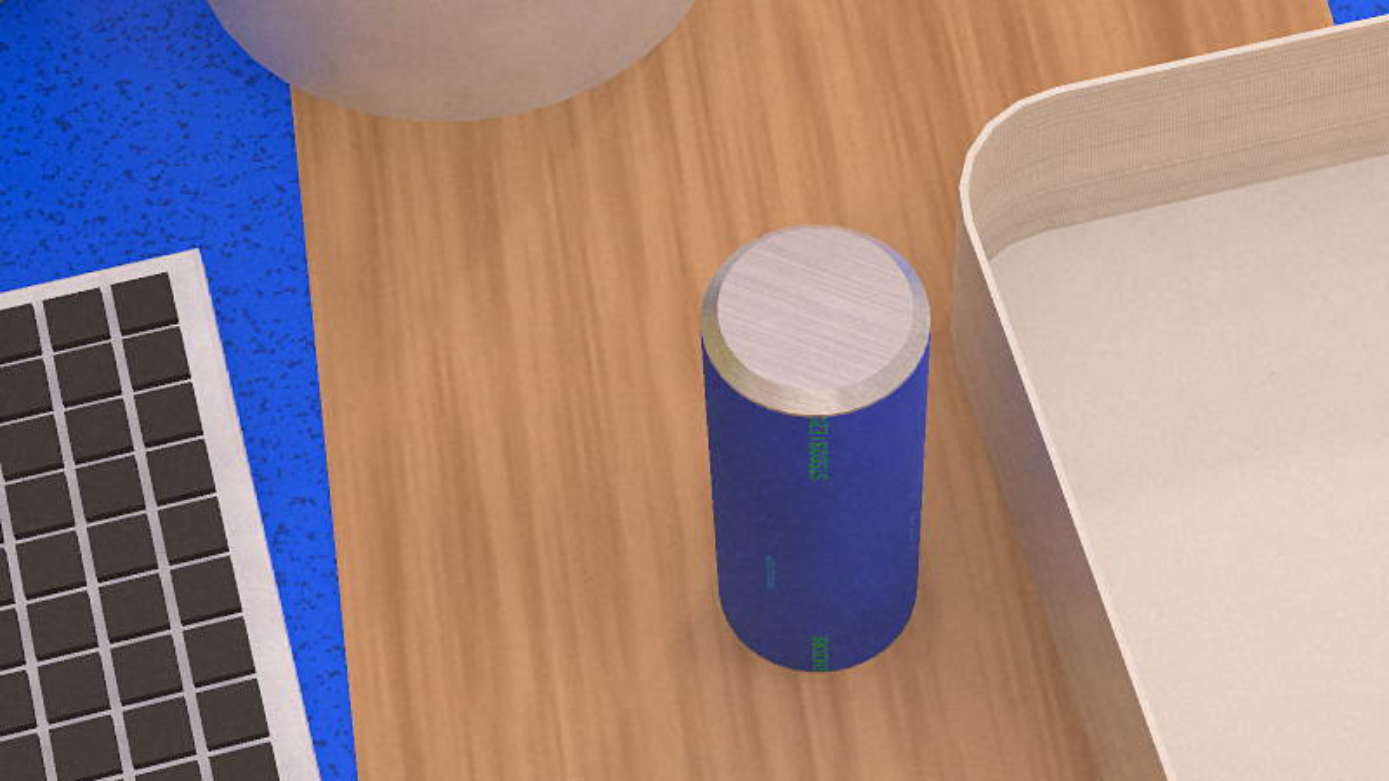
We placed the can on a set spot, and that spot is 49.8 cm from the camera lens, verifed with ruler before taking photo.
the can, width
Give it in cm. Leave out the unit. 3.8
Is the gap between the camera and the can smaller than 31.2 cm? no
